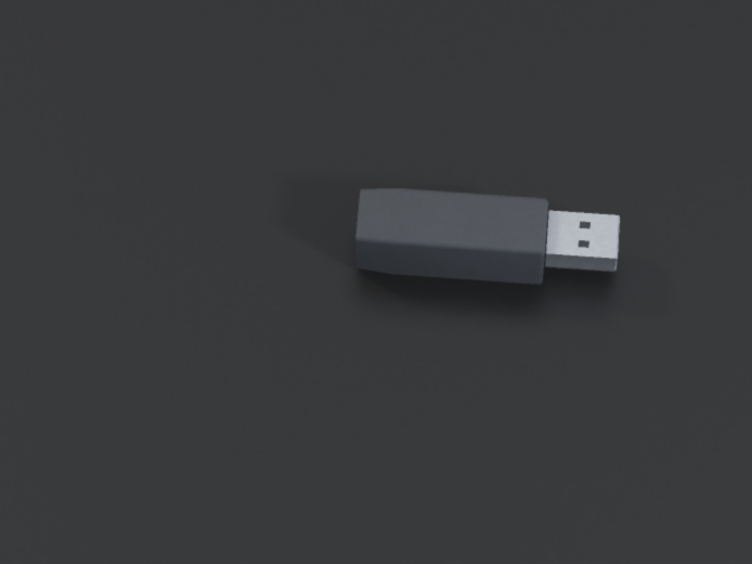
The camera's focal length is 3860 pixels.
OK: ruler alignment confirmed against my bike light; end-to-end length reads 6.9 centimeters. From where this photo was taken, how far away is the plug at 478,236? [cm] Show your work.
Actual size ≈ 4.3 cm
Edges: (356, 228), (618, 246)
Size in the image = √((618 - 356)² + (246 - 228)²) = 263 px
Depth = focal length × actual size / size in the image = 3860 × 4.3 / 263 = 63.1 cm
